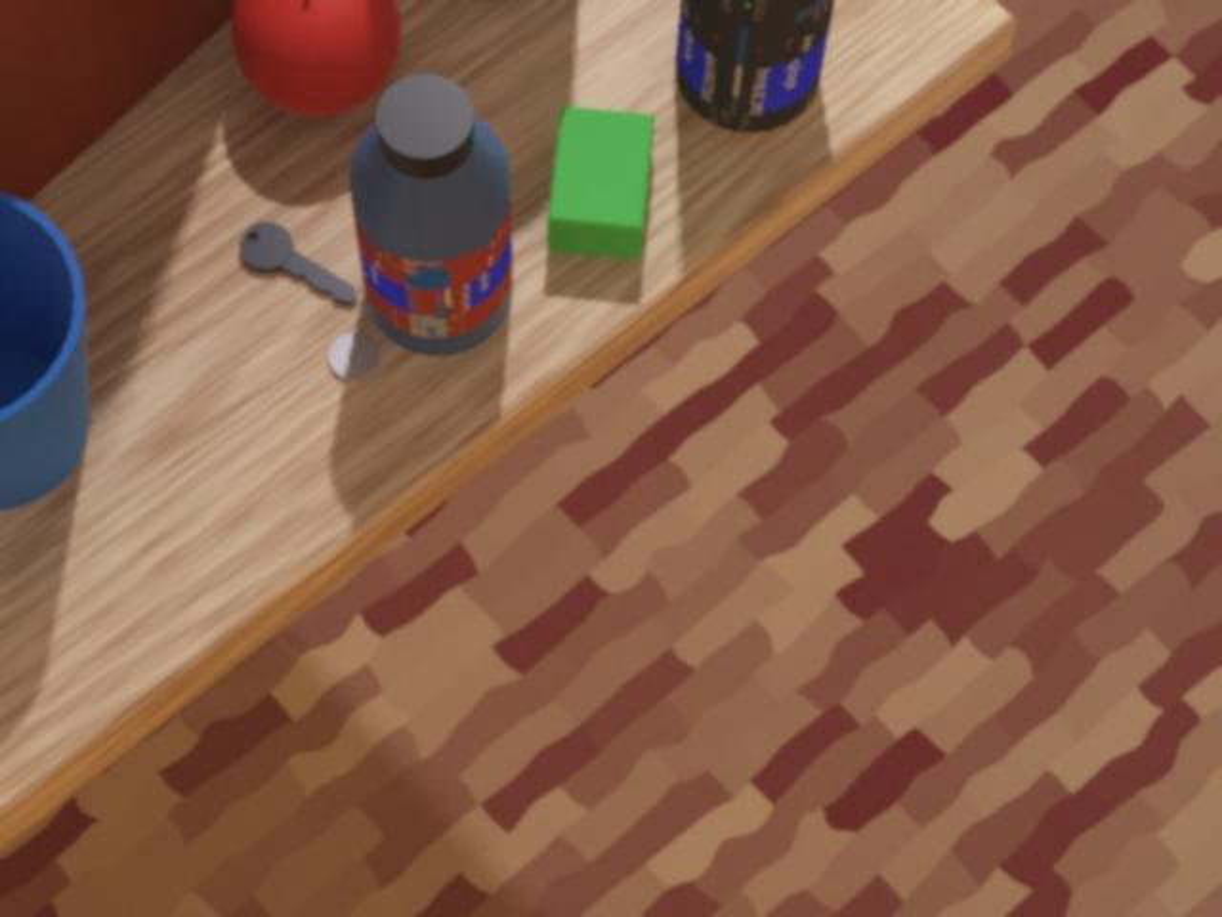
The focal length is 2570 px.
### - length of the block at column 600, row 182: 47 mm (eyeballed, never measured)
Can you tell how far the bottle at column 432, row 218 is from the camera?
810 mm

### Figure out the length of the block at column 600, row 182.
51 mm

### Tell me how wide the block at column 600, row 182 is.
33 mm

